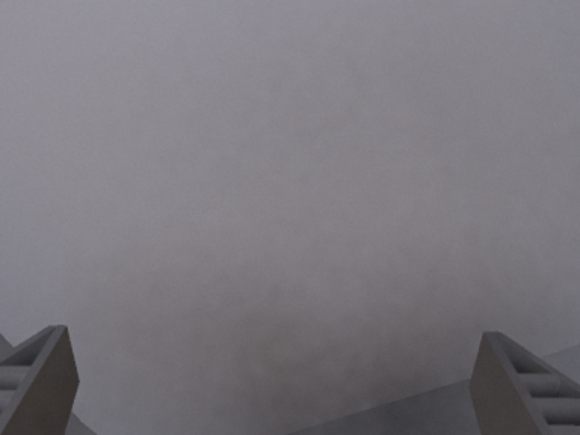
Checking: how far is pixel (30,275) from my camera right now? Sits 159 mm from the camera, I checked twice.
The camera is 159 mm from pixel (30,275).
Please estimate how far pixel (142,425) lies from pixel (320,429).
I get 57 mm.
